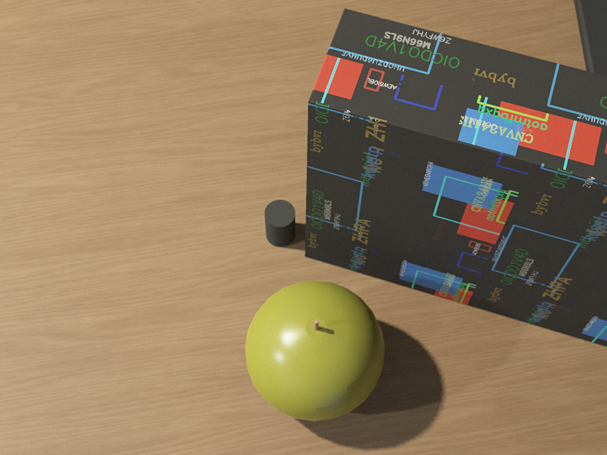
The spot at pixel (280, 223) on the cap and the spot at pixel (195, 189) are 0.075 m apart.
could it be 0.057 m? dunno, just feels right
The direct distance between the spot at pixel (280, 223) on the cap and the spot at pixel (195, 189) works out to 0.075 m.
